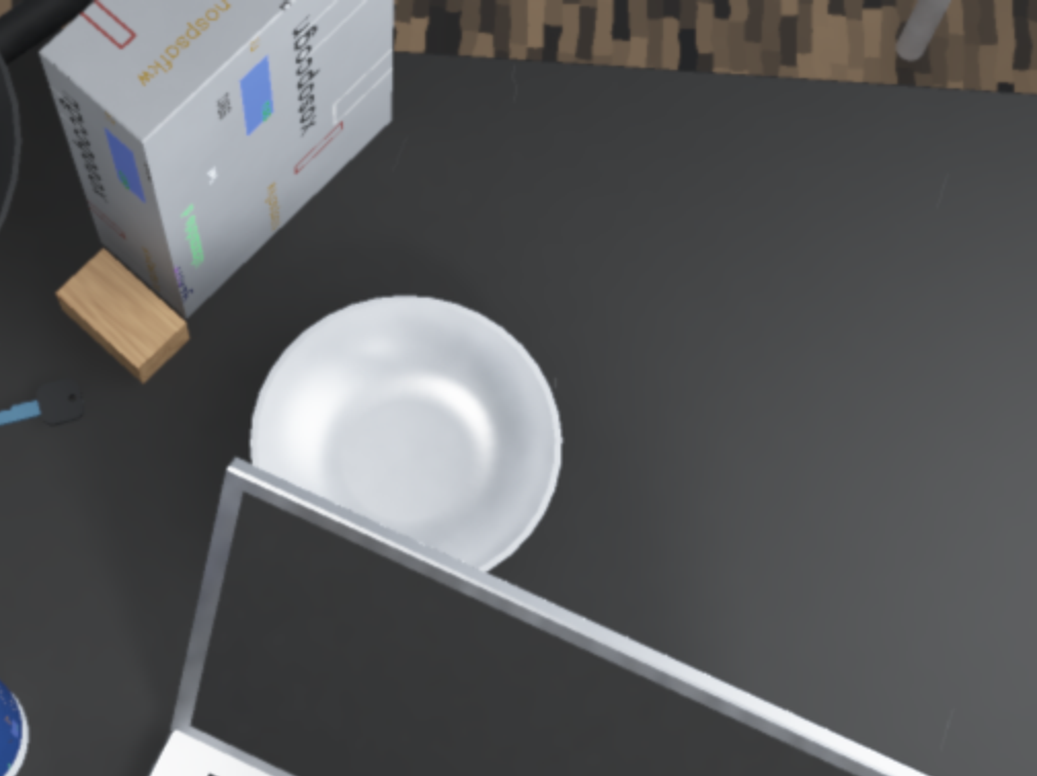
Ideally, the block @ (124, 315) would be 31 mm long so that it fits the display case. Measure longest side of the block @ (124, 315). 63 mm
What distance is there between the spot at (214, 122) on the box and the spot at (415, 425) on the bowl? 205 mm
